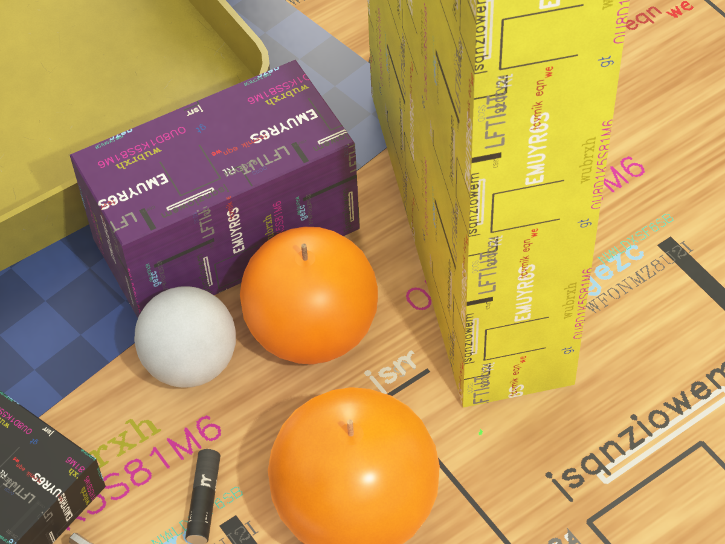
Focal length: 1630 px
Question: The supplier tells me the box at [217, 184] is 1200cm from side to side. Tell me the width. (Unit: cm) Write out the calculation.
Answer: 1200cm can't be right, so I'll go by the picture.
Distance from the camera ≈ 79.8 cm
Endpoints: (188, 105), (251, 256)
Size in pixels = √((251 - 188)² + (256 - 105)²) = 164 px
True size = distance from the camera · size in pixels / focal length = 79.8 · 164 / 1630 = 8.0 cm
